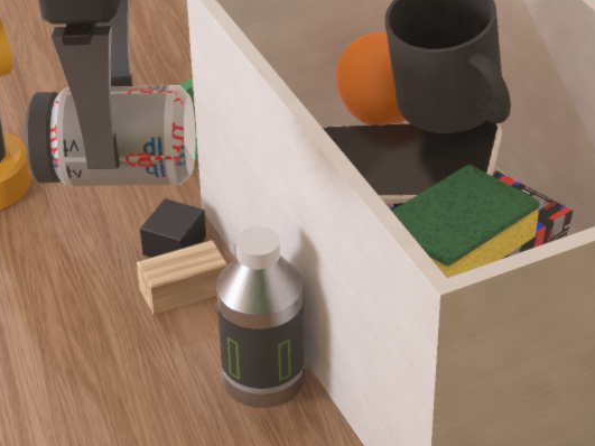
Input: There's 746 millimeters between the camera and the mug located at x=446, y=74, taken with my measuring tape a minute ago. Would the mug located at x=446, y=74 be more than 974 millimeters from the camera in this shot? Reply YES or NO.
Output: NO
